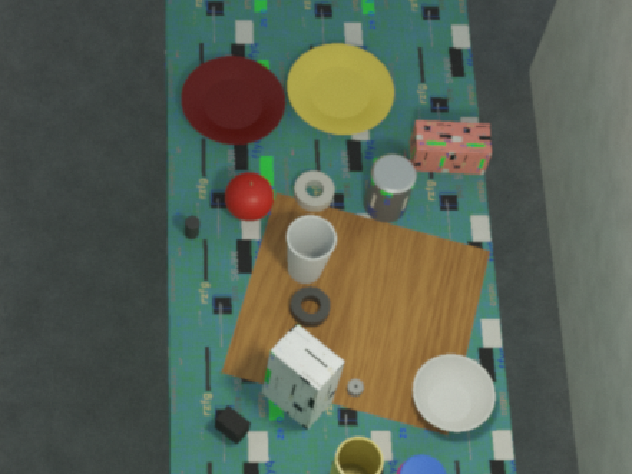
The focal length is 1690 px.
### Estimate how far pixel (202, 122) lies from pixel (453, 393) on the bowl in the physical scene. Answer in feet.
2.1 ft.

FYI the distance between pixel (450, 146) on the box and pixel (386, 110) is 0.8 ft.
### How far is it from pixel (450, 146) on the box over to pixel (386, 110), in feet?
0.8 ft.

